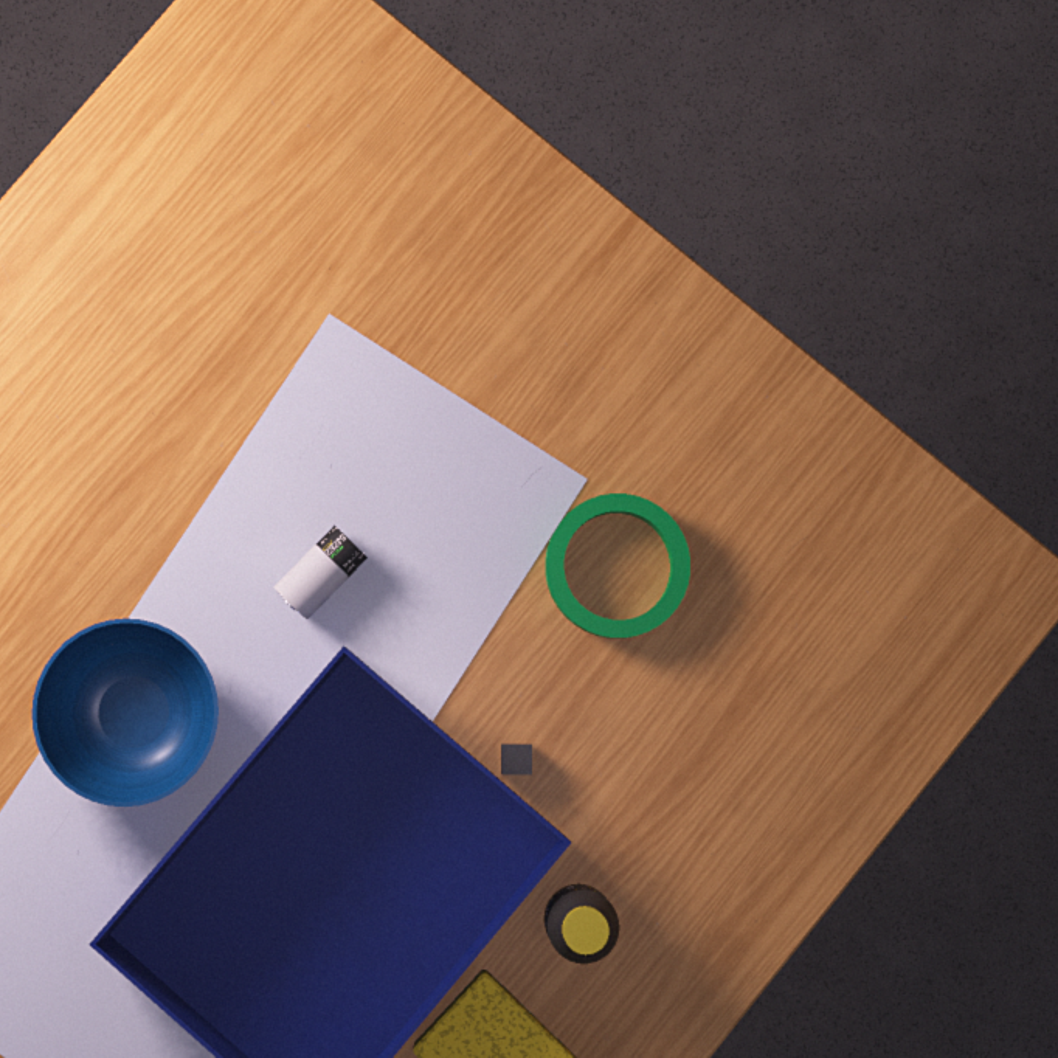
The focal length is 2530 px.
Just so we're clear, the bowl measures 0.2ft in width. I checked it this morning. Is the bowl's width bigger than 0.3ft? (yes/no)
no
